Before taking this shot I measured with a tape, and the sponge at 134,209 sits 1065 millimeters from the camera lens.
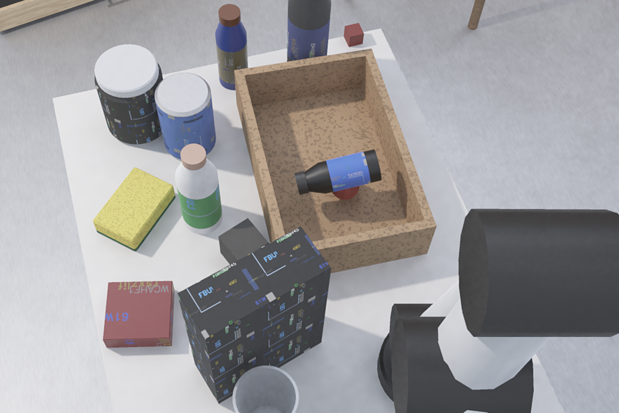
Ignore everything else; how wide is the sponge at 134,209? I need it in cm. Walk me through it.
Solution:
Distance from the camera ≈ 106.5 cm (as stated)
Edges: (113, 193), (155, 223)
Span in the image = √((155 − 113)² + (223 − 193)²) = 52 px
Focal length ≈ 810 px
True span = distance from the camera × span in the image / focal length = 106.5 × 52 / 810 = 6.8 cm
